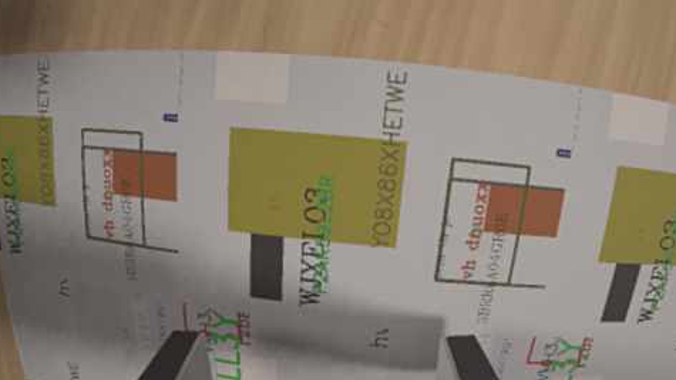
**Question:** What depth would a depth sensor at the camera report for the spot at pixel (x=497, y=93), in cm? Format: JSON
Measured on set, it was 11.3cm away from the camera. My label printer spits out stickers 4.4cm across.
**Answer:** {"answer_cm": 11.3}

